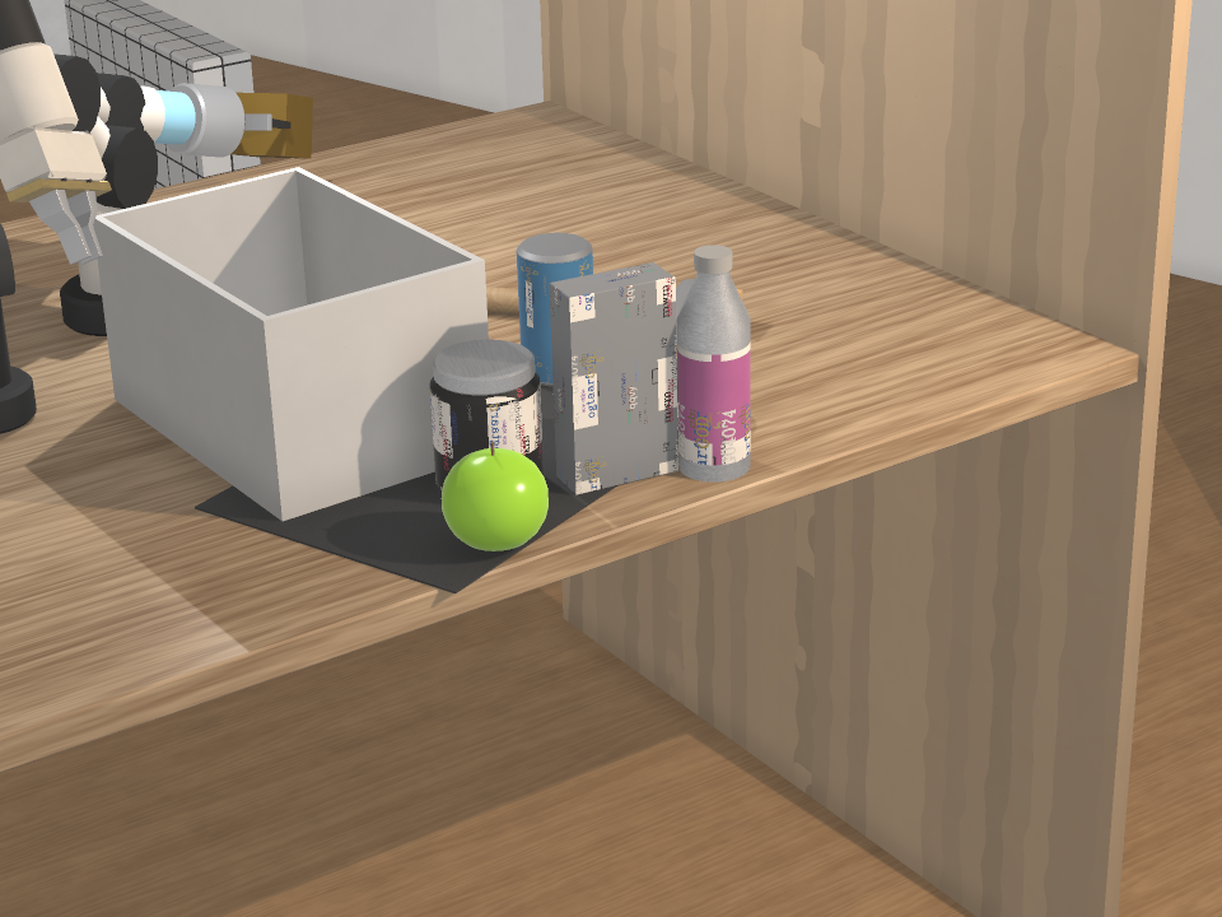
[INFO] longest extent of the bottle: 0.19 m
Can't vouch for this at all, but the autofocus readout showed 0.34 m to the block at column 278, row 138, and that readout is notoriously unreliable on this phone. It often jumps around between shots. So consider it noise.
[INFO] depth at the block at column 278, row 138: 2.47 m
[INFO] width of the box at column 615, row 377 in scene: 0.1 m
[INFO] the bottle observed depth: 1.9 m
